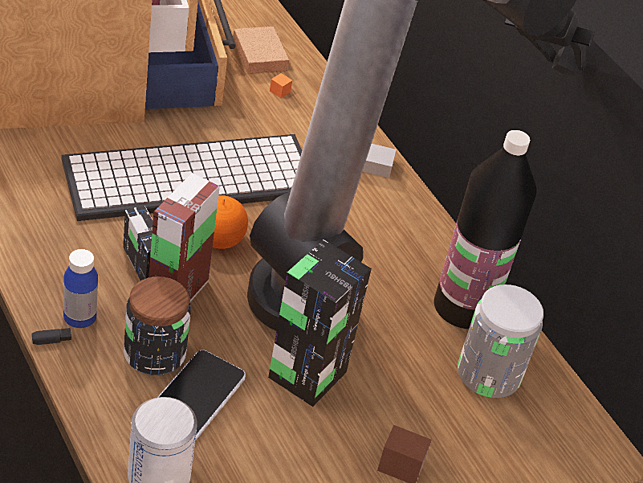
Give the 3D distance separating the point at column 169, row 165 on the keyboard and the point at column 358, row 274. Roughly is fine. around 47 centimeters
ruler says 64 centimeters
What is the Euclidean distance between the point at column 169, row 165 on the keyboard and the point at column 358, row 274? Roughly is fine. 64 centimeters
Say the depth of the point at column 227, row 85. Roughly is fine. around 288 centimeters
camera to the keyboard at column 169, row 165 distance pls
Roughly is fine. around 263 centimeters
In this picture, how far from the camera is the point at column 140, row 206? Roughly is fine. around 254 centimeters
